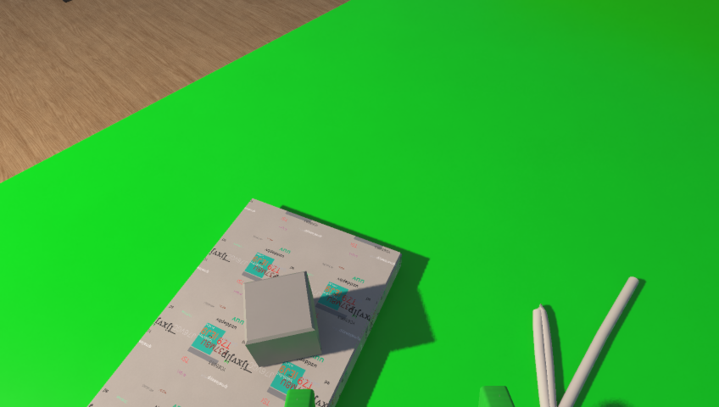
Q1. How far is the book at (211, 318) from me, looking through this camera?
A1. 266 millimetres.

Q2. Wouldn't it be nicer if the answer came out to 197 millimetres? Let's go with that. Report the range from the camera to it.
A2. 266 millimetres.

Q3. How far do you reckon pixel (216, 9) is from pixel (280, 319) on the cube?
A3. 1861 millimetres.

